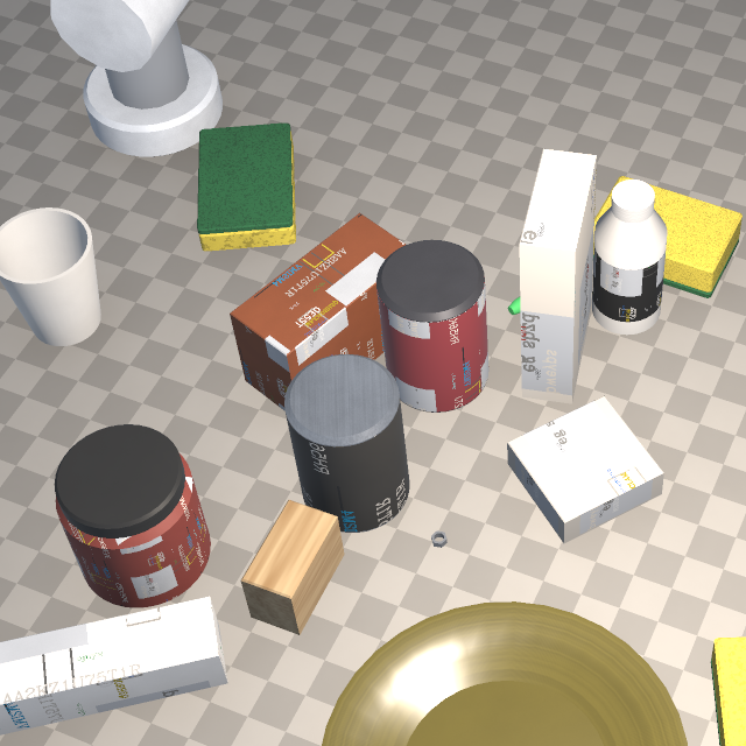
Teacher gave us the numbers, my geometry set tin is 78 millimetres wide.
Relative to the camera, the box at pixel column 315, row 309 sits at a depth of 1143 millimetres.
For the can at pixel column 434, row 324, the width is 72 millimetres.
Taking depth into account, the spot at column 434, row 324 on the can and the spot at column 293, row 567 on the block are 186 millimetres apart.
